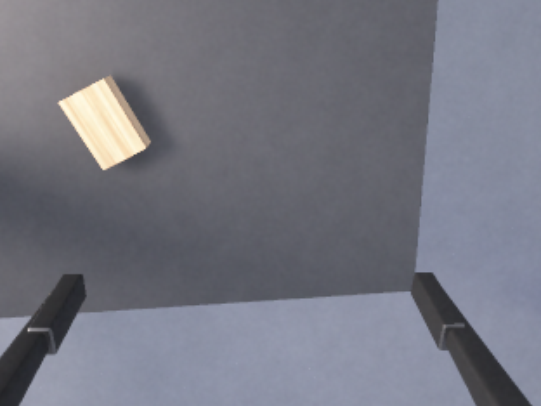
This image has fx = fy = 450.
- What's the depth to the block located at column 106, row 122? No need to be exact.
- 33 cm.
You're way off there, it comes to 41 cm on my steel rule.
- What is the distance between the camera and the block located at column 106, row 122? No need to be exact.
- 41 cm.
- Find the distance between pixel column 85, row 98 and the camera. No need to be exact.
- 40 cm.
